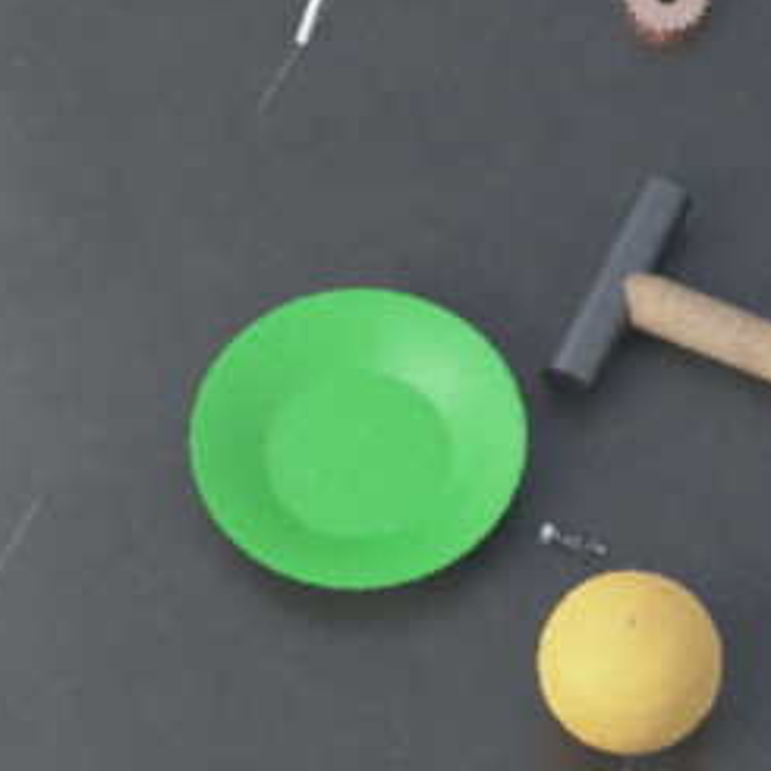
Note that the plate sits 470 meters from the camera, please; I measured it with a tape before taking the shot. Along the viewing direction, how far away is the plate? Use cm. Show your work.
470 meters can't be right, so I'll go by the picture.
True size: about 15.0 cm
Endpoints: (193, 438), (523, 438)
Size in pixels = 523 - 193 = 330 px
Focal length: about 6920 px
Depth = focal length * true size / size in pixels = 6920 * 15.0 / 330 = 314.5 cm
